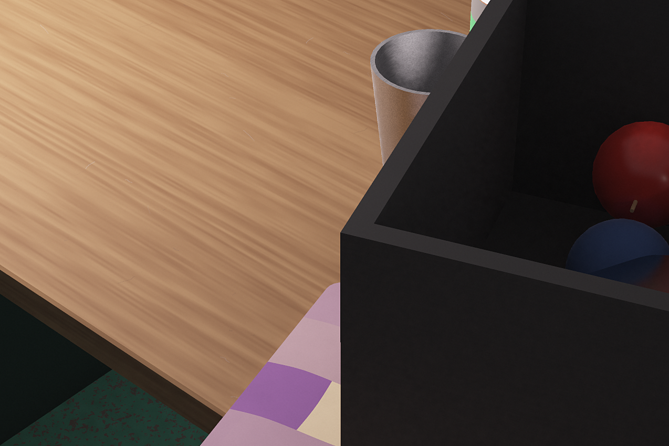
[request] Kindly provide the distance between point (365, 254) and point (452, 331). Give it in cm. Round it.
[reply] 6 cm
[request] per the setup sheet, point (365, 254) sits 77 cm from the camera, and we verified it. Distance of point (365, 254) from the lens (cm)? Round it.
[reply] 77 cm
